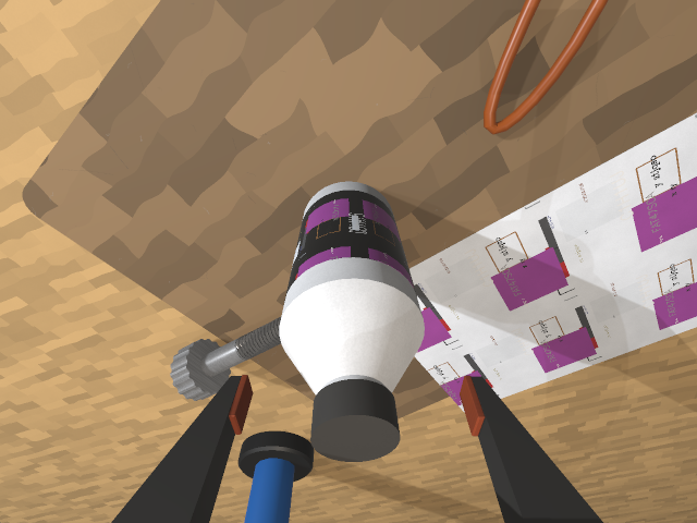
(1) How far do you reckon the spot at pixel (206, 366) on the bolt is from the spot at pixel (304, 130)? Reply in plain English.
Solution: Roughly 20 cm.
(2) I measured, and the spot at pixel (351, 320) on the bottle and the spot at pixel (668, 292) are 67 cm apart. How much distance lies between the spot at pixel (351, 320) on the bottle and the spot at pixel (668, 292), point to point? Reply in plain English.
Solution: 67 cm, going by the figure you gave.
